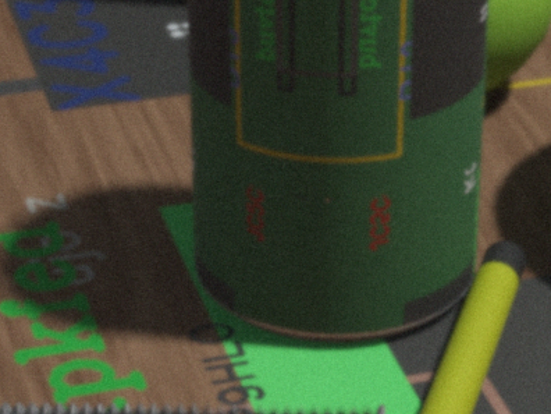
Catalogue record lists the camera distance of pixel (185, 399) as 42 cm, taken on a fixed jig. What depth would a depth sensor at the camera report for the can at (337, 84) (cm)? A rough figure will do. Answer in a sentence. The can at (337, 84) has a depth from the camera of 40 cm.
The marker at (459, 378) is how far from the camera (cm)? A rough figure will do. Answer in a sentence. In camera coordinates, the marker at (459, 378) has a depth of 41 cm.
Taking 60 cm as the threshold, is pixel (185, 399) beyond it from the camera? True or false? False.
